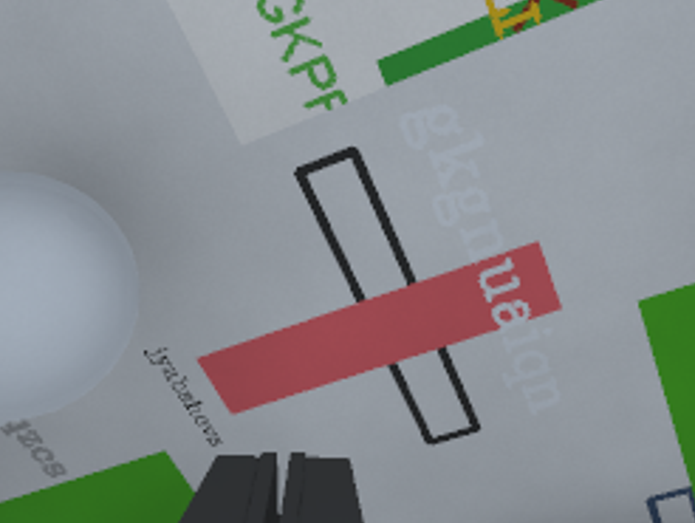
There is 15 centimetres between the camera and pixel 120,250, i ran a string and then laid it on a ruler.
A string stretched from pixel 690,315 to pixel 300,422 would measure 10.4 centimetres.
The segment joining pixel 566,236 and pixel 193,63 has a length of 9.3 centimetres.
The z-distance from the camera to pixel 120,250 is 15 centimetres.
